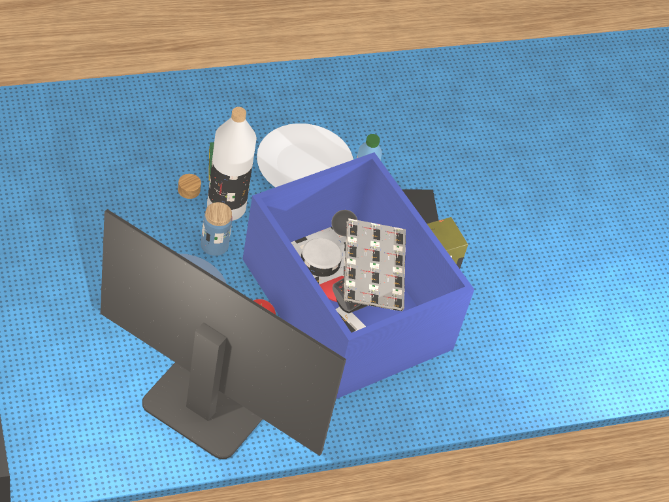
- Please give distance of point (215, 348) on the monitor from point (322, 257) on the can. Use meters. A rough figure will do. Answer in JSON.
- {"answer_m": 0.4}
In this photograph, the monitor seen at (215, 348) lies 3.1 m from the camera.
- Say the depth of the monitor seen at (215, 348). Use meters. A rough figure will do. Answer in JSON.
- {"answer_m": 3.1}
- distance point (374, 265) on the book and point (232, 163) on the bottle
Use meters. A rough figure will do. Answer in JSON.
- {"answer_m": 0.4}
